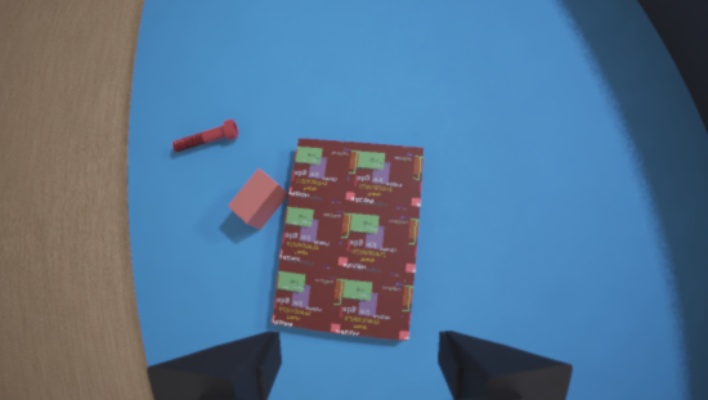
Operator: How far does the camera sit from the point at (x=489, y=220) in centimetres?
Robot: The range from the camera to the point at (x=489, y=220) is 38.9 centimeters.
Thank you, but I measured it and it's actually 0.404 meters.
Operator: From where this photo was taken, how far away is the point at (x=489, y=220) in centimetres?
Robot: Measured from the camera, the point at (x=489, y=220) is 40.4 centimeters away.
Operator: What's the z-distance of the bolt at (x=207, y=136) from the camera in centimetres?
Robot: The camera is separated from the bolt at (x=207, y=136) by 43.7 centimeters.
